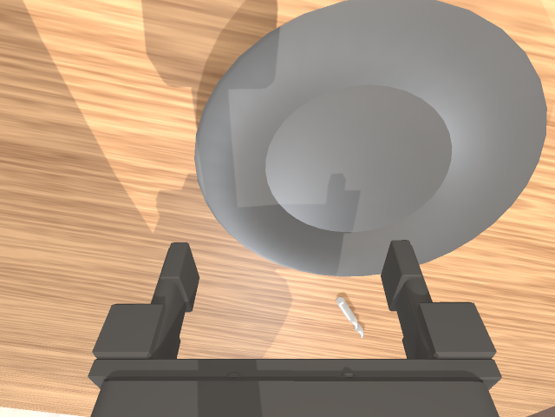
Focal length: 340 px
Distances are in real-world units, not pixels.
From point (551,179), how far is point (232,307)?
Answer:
Roughly 34.4 centimetres.
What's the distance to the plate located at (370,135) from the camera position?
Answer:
Roughly 23.3 centimetres.
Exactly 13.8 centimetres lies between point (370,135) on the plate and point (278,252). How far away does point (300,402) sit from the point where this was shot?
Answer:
Roughly 9.3 centimetres.
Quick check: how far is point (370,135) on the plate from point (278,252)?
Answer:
13.8 centimetres.
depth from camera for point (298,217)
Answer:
Roughly 29.6 centimetres.
